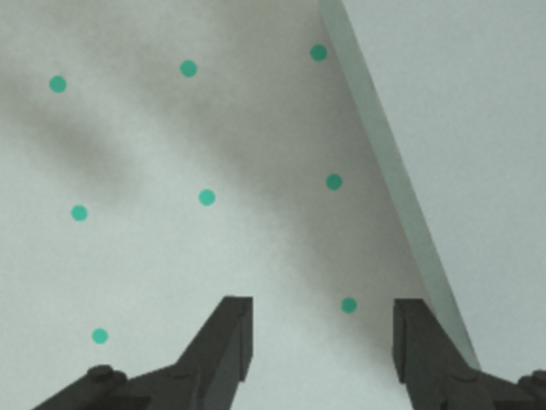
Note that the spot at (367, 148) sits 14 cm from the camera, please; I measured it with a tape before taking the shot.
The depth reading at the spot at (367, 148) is 14 cm.
